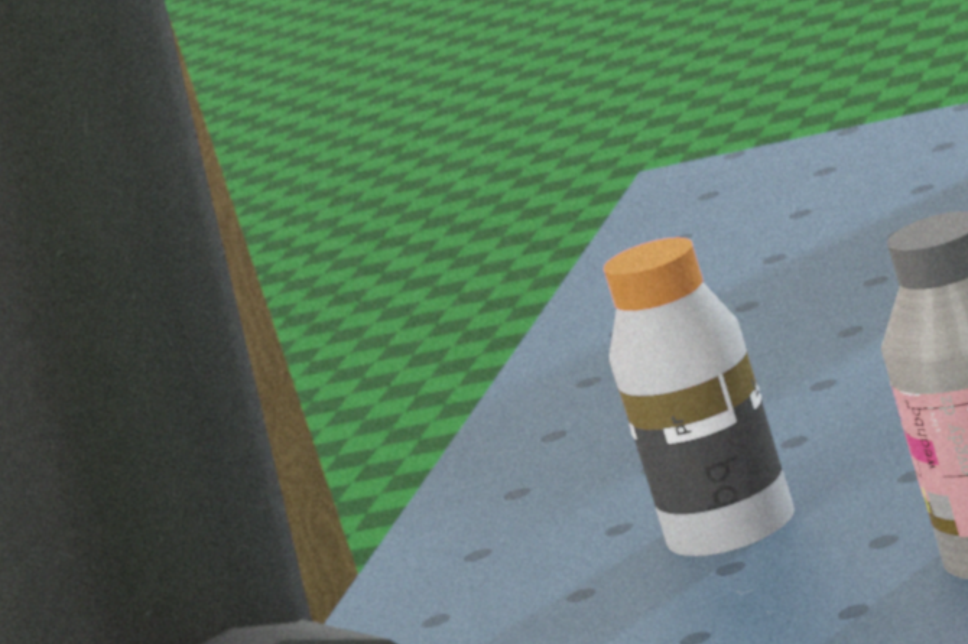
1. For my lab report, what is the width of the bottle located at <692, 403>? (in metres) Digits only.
0.04
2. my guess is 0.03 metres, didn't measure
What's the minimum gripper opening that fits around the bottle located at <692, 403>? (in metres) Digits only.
0.04
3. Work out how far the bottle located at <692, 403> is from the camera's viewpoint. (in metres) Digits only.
1.32
